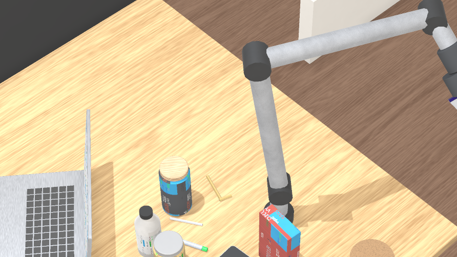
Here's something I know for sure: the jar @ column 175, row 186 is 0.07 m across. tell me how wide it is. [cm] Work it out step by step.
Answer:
True span: about 7.0 cm, as given
Answer: 7.0 cm
